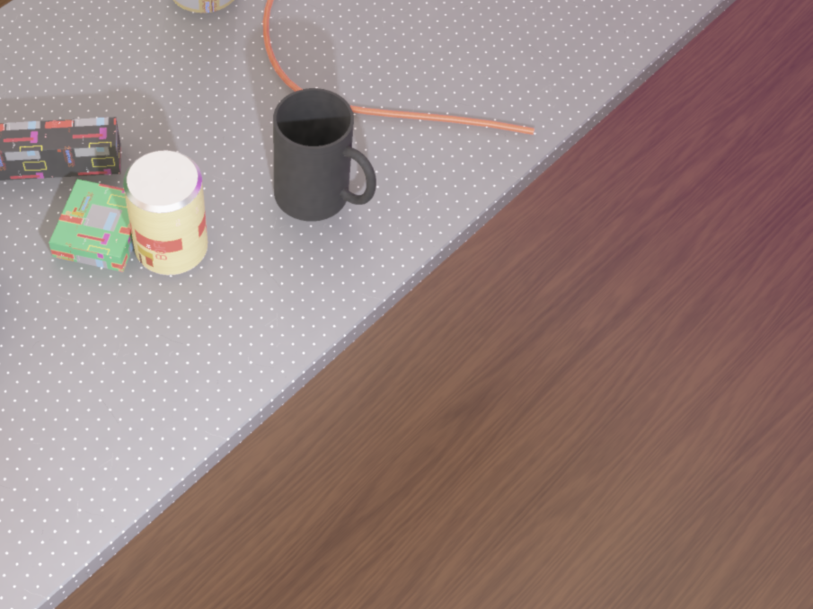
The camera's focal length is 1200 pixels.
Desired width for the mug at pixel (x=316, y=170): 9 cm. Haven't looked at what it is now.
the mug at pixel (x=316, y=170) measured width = 8 cm
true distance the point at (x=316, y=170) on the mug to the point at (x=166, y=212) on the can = 16 cm
